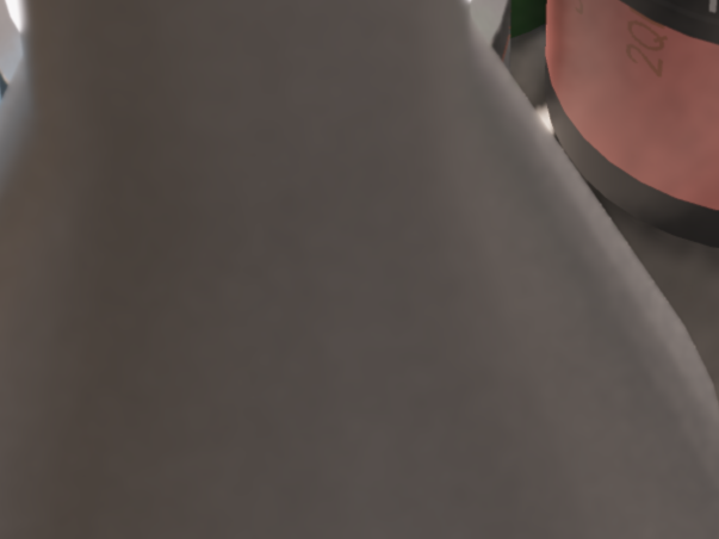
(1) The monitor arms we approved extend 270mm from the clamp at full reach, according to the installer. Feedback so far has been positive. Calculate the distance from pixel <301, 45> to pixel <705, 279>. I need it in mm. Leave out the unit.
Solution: 318
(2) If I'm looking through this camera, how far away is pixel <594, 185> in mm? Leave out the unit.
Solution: 502
